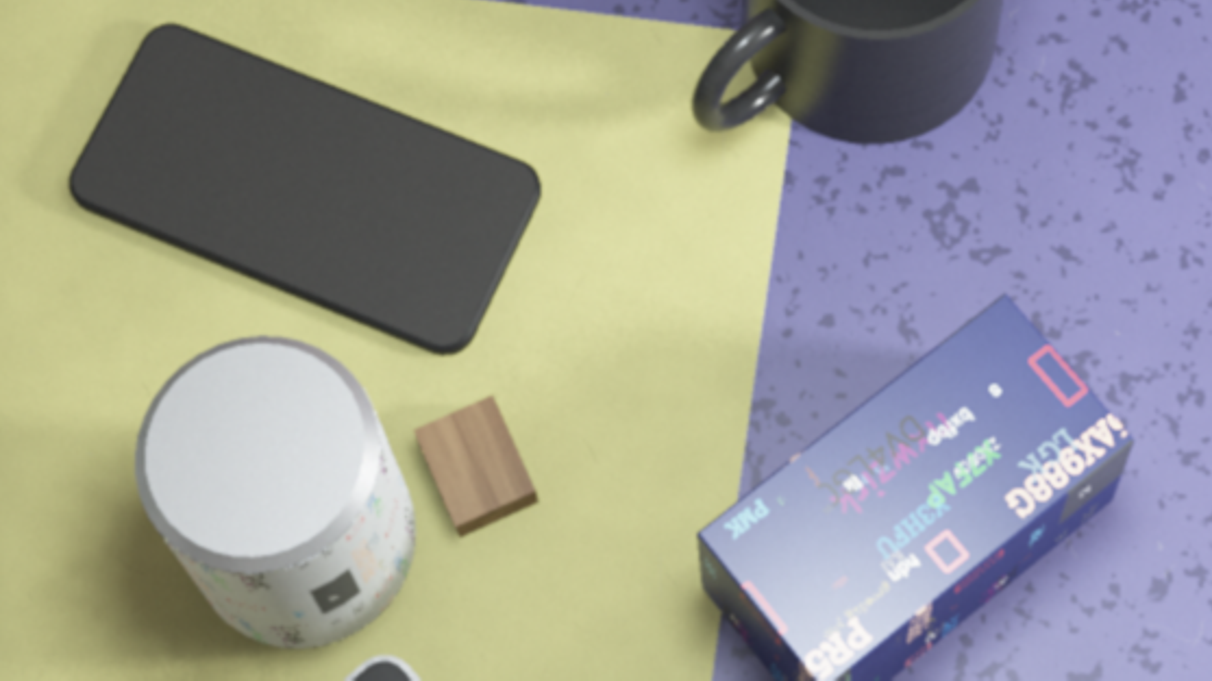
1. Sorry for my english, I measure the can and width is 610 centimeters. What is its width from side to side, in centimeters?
It looks closer to 7 centimeters, so I'd double-check that 610 centimeters.
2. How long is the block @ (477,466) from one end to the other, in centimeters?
3.9 centimeters
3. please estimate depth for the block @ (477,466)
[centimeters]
102.9 centimeters
